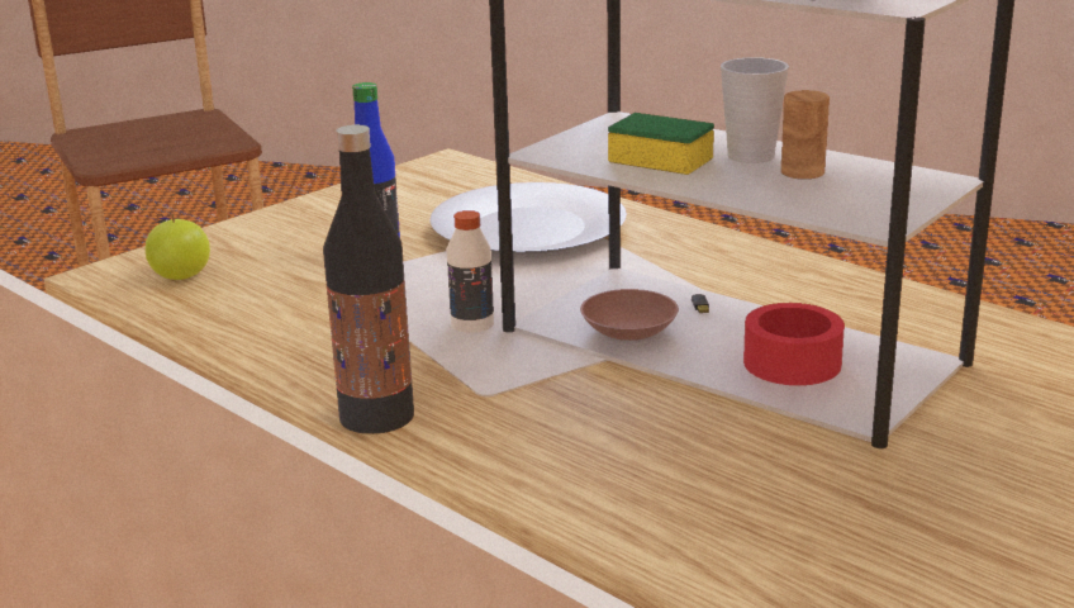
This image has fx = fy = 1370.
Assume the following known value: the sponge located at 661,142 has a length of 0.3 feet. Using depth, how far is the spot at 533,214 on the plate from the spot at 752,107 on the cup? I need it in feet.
1.5 feet
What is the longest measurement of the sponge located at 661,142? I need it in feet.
0.3 feet
